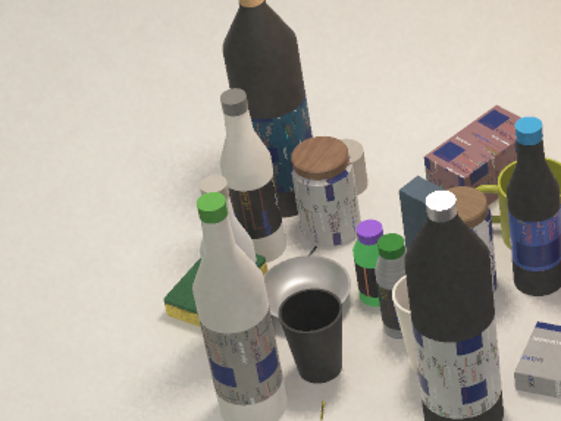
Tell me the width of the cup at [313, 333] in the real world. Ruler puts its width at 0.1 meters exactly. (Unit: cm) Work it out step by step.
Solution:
Physical size ≈ 10.0 cm (from the question)
No estimate is needed, so the answer is 10.0 cm.
